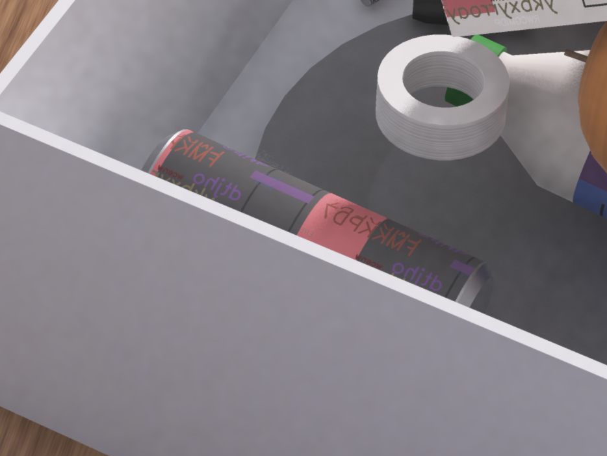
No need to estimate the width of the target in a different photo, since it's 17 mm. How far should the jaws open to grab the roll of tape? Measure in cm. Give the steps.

Depth ≈ 99.1 cm
Edges: (377, 90), (506, 104)
Size in pixels = √((506 − 377)² + (104 − 90)²) = 130 px
Focal length ≈ 2580 px
Real size = depth × size in pixels ÷ focal length = 99.1 × 130 ÷ 2580 = 5.0 cm
